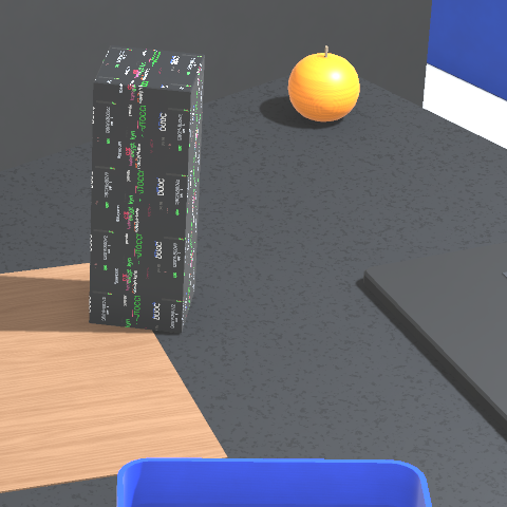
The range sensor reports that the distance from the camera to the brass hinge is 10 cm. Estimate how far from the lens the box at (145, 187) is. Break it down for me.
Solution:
Physical size ~ 20.9 cm
Opposite edges: (138, 327), (149, 48)
Size in pixels = sqrt((149 - 138)**2 + (327 - 48)**2) = 279 px
Focal length ~ 2490 px
Depth = focal length * physical size / size in pixels = 2490 * 20.9 / 279 = 186.5 cm
